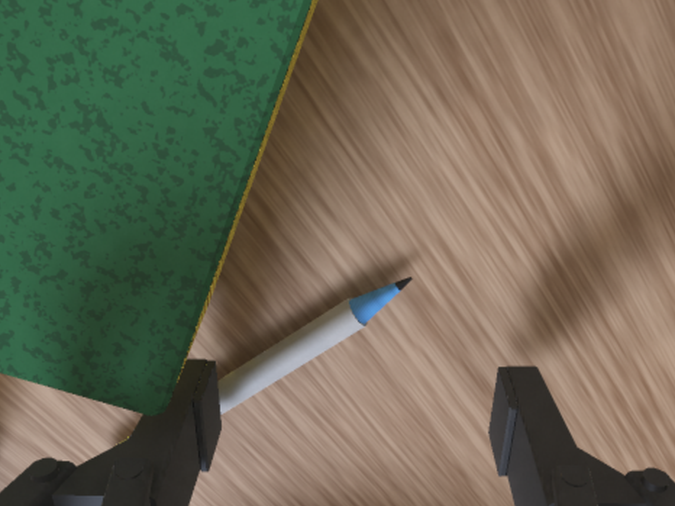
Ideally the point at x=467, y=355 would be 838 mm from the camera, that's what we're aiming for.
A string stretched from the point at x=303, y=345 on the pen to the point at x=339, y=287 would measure 16 mm.
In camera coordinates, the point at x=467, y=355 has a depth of 161 mm.
